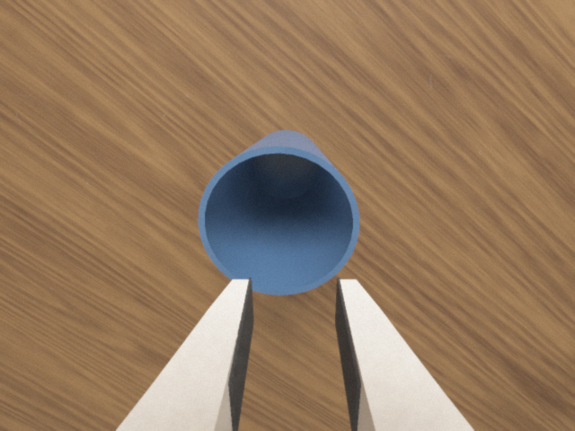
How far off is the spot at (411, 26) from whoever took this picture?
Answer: Approximately 247 millimetres.
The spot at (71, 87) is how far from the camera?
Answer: Approximately 267 millimetres.
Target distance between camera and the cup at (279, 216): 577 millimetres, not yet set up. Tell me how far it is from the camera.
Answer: Approximately 262 millimetres.
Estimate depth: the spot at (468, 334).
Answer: Approximately 333 millimetres.
